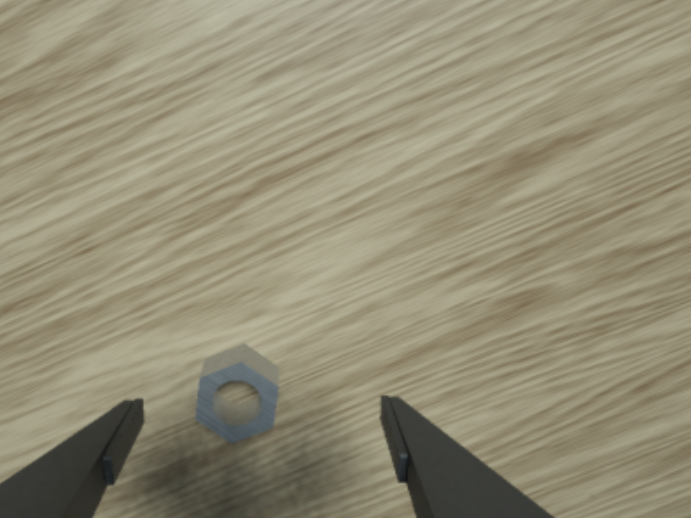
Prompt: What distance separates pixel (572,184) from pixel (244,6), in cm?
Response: Taking depth into account, pixel (572,184) and pixel (244,6) are 17.7cm apart.

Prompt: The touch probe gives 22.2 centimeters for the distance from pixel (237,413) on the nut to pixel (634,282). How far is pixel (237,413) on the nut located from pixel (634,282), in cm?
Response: From pixel (237,413) on the nut to pixel (634,282) it is 22.2cm.

